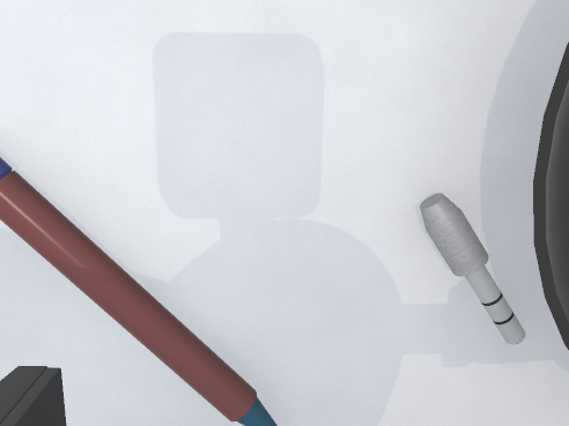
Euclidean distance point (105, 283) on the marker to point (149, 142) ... 3.9 cm
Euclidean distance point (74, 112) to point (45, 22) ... 2.3 cm
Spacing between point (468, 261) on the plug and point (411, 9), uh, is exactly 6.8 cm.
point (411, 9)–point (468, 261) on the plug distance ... 6.8 cm
